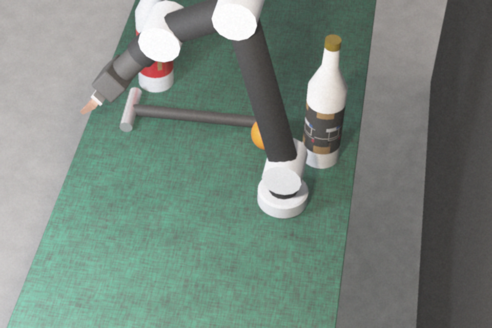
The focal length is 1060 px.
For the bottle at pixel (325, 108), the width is 0.07 m.
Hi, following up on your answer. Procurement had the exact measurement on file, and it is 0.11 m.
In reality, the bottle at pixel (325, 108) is 0.11 m wide.
